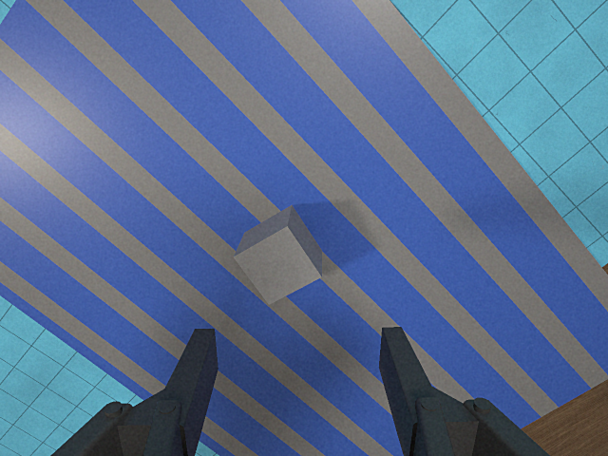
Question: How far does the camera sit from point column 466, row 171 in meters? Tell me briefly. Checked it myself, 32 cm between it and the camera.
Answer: That's given as 0.32 m.

